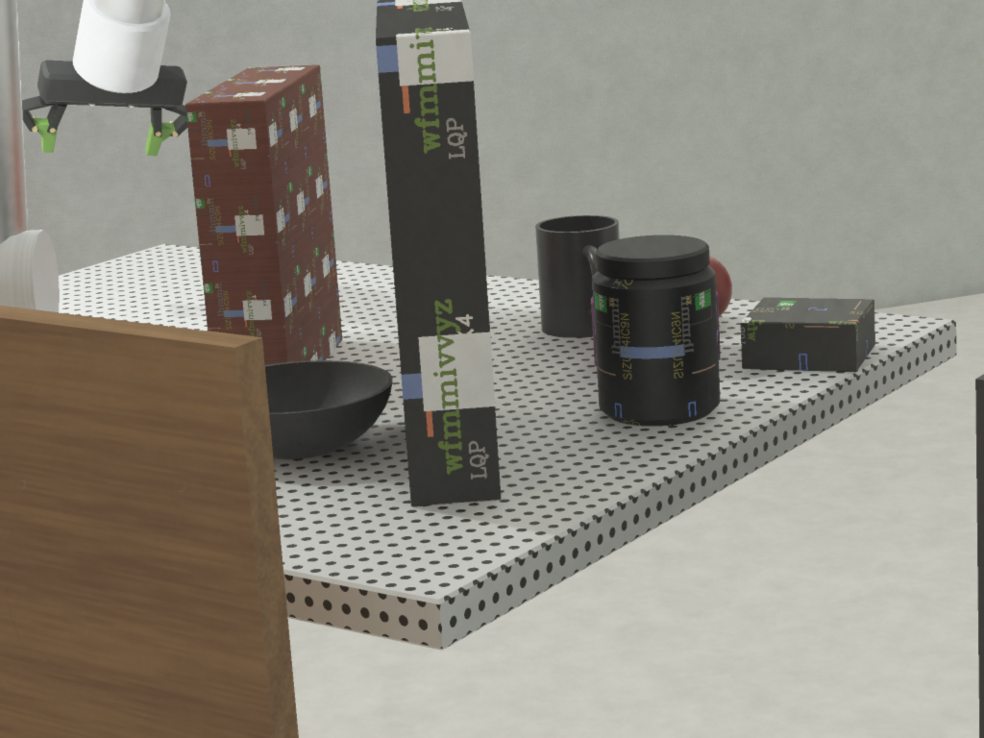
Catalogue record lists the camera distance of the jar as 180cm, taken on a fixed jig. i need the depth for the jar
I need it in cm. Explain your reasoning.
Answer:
Distance from the camera ≈ 180.0 cm (given)
So the depth is 180.0 cm.
